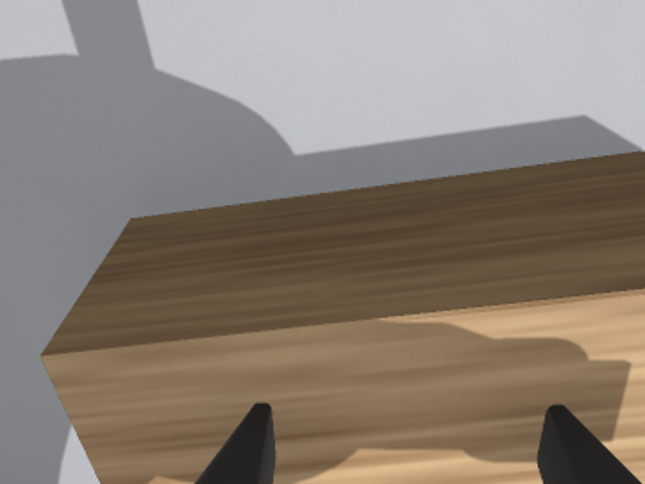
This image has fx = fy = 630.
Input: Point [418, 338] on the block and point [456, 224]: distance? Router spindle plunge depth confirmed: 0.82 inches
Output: 1.3 inches
